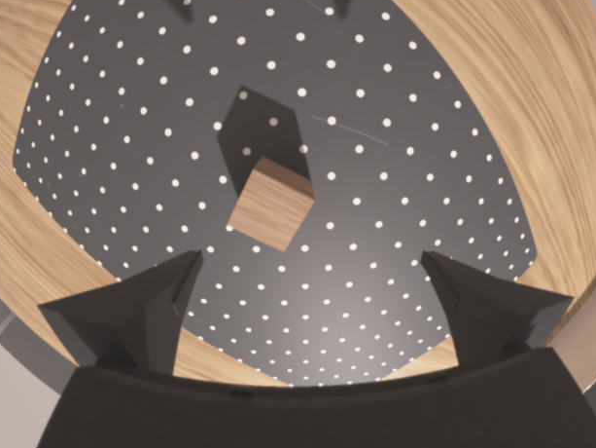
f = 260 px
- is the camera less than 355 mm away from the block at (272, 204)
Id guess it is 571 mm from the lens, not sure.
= yes
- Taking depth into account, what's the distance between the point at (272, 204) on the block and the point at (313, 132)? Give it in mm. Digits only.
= 54
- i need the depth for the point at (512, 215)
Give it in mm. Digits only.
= 179
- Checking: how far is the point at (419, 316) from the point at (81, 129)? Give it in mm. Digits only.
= 343
